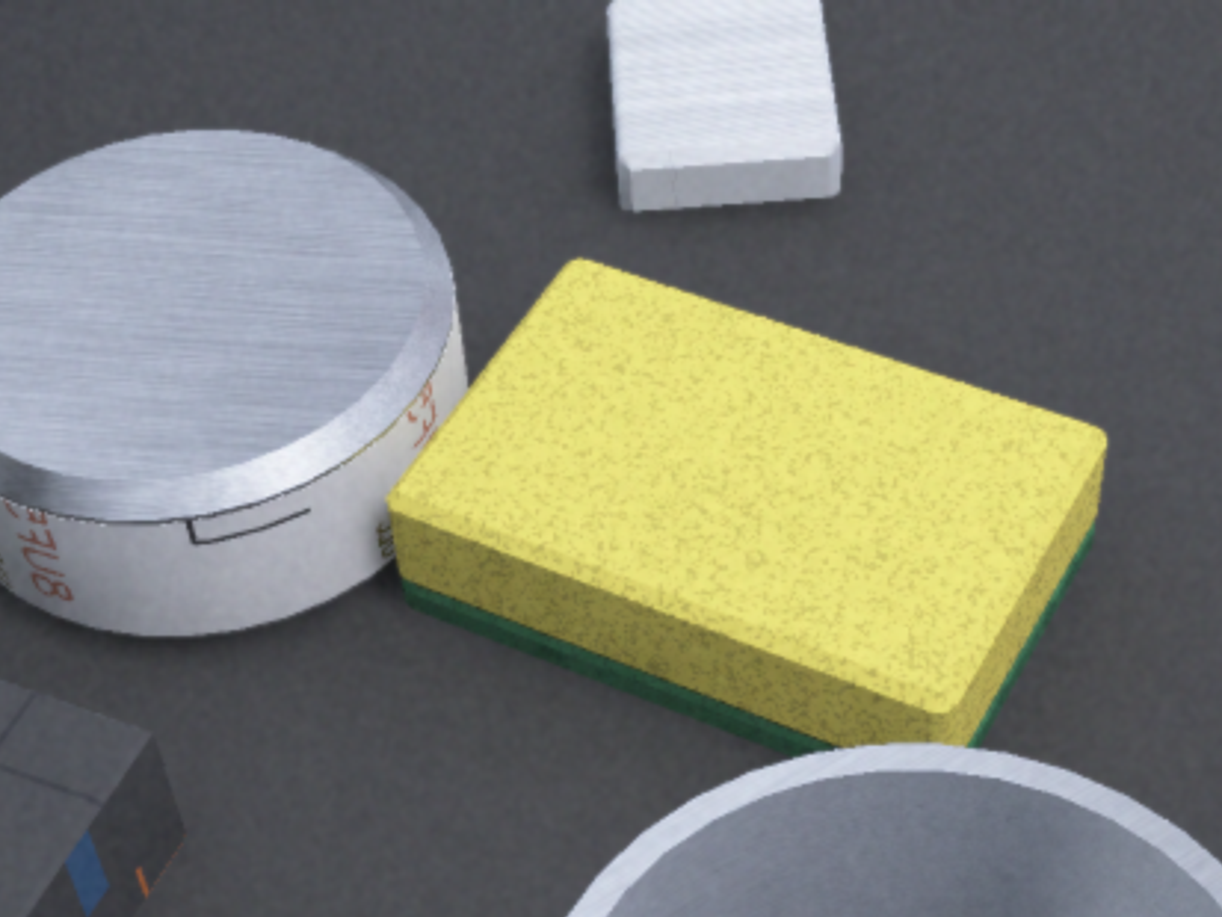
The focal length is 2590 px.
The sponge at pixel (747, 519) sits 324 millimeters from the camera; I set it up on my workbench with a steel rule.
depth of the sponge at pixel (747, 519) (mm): 324
